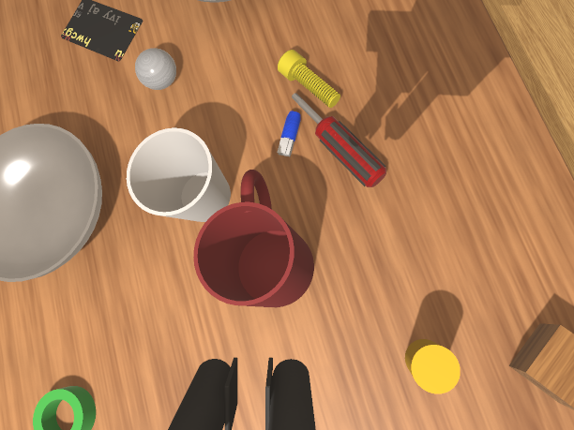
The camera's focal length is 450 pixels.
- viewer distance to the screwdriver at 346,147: 39cm
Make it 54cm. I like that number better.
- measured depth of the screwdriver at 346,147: 39cm
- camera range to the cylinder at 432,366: 30cm
